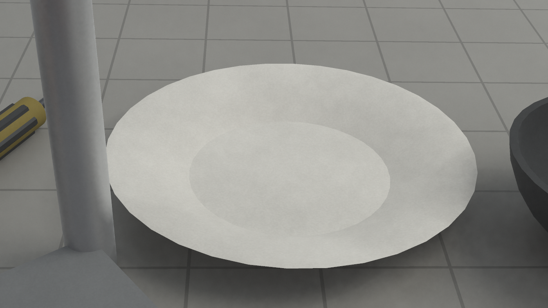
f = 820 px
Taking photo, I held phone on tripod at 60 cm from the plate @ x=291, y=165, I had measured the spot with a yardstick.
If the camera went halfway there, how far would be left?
Going by the figure you gave, it's 30 cm.
